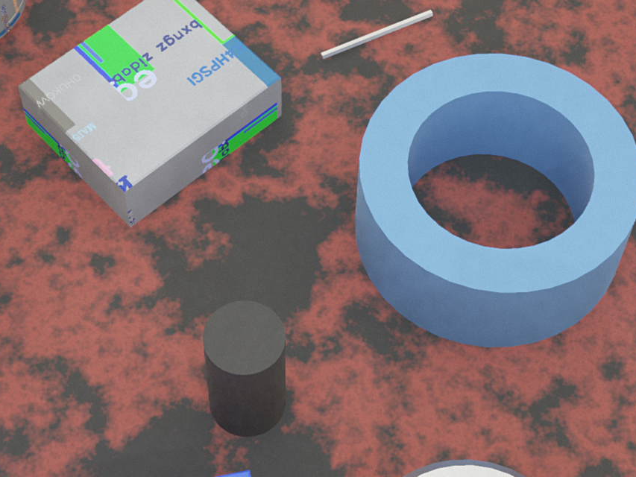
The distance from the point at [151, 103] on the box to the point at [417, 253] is 139 millimeters.
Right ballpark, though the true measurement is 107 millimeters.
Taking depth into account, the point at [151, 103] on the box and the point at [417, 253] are 107 millimeters apart.
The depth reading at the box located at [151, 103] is 518 millimeters.
